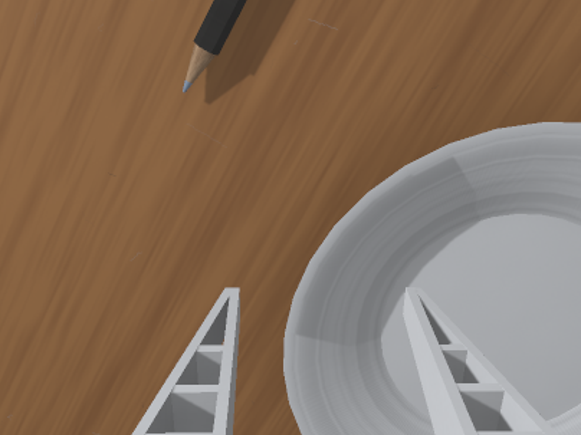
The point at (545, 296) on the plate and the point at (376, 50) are 10 cm apart.
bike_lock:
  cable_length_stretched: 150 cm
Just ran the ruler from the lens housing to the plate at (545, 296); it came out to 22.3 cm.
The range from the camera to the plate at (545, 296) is 22.3 cm.
